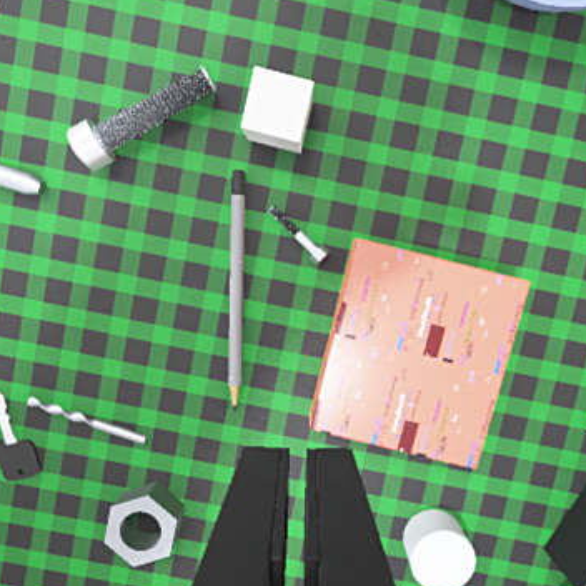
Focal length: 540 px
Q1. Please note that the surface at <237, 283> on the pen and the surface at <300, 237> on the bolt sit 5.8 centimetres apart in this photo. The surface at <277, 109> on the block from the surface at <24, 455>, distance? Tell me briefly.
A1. I get 32.2 centimetres.

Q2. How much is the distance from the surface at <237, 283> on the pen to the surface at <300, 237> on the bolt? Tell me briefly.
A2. I'll go with the given 5.8 centimetres.

